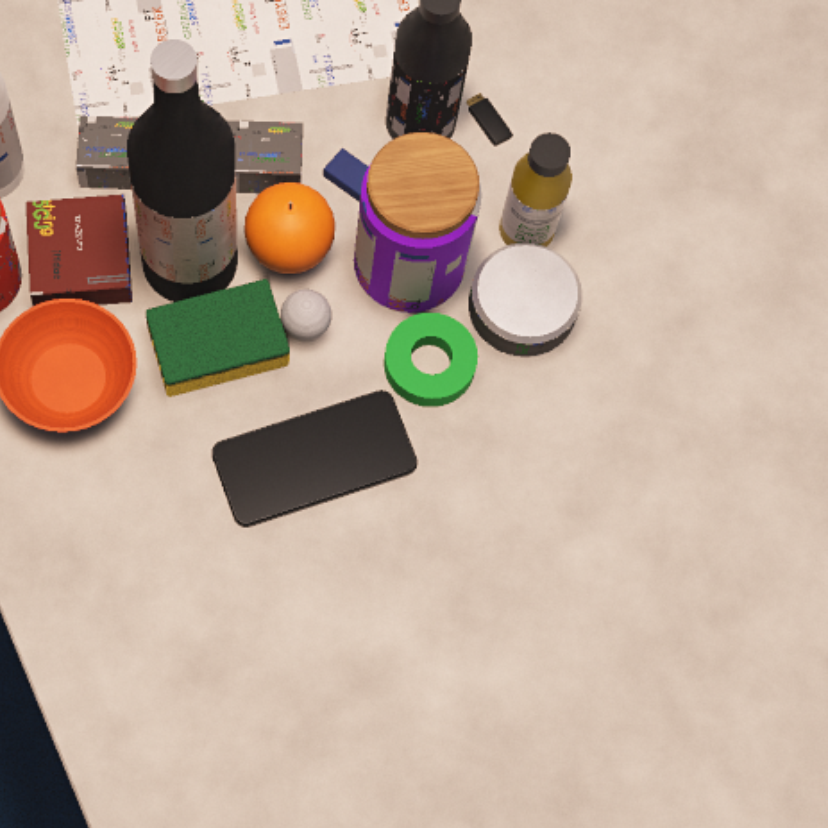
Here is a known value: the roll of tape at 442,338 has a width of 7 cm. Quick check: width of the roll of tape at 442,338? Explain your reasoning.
Actual span = 7.0 cm (your figure)
There's nothing to calculate: the width is 7.0 cm.
